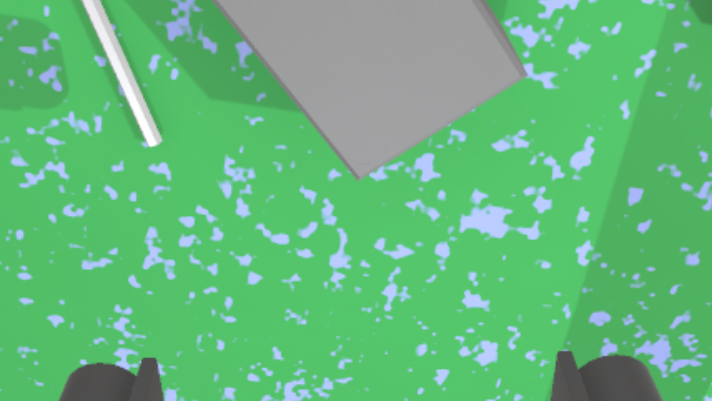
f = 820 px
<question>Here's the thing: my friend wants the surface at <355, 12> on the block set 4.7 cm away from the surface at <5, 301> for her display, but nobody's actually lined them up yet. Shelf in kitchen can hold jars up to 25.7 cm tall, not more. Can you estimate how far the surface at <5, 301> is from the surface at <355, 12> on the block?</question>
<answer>I'd say 14.7 cm.</answer>
